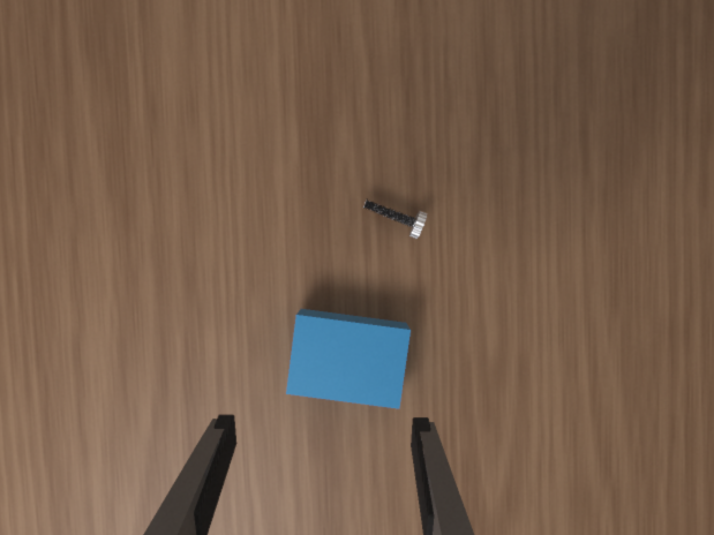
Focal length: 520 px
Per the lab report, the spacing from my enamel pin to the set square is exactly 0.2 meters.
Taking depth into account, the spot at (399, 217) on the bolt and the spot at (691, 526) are 0.233 meters apart.
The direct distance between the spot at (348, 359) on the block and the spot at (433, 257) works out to 0.07 meters.
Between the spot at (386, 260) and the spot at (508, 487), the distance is 0.141 meters.
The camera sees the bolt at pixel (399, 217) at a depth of 0.266 meters.
